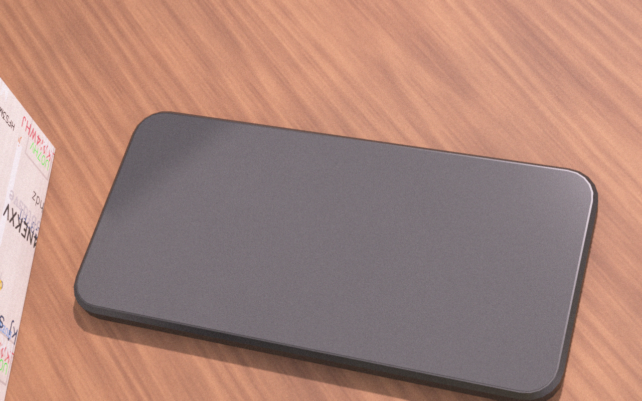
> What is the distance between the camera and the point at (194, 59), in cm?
42.5 cm.
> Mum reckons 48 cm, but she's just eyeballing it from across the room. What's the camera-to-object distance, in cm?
42.5 cm.
